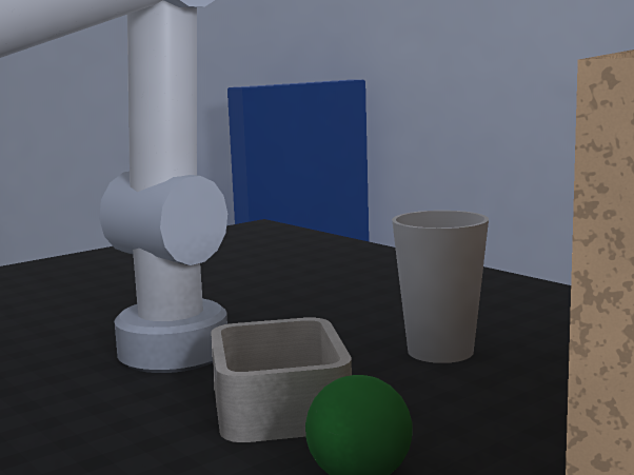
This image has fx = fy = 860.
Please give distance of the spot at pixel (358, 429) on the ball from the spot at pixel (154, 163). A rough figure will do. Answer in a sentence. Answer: The segment joining the spot at pixel (358, 429) on the ball and the spot at pixel (154, 163) has a length of 11 in.
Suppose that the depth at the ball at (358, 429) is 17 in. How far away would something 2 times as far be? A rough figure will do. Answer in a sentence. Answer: That would be 34 in.
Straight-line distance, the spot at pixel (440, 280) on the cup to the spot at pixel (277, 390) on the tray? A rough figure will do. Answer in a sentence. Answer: The 3D distance between the spot at pixel (440, 280) on the cup and the spot at pixel (277, 390) on the tray comes to 6 in.
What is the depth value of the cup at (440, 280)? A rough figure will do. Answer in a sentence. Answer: The depth of the cup at (440, 280) is 24 in.
